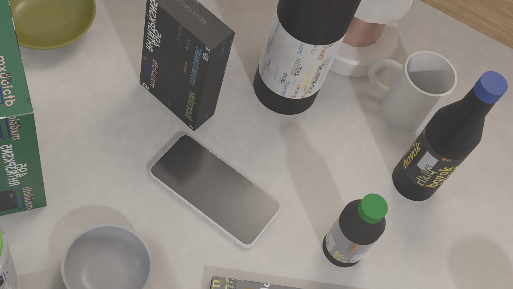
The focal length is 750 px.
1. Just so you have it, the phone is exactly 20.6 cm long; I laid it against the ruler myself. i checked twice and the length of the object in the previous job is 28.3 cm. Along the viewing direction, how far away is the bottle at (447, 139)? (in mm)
Relative to the camera, the bottle at (447, 139) sits at a depth of 1105 millimetres.
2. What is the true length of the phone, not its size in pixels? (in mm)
The longest visible dimension of the phone is 206 millimetres.
